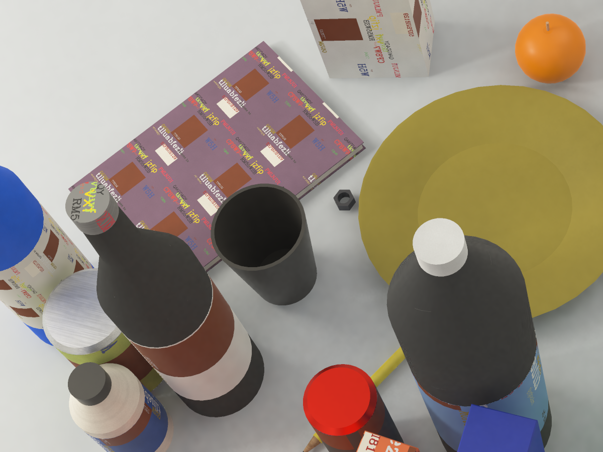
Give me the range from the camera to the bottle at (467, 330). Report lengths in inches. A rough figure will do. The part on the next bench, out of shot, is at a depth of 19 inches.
about 31 inches
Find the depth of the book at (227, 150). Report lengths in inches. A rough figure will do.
about 47 inches
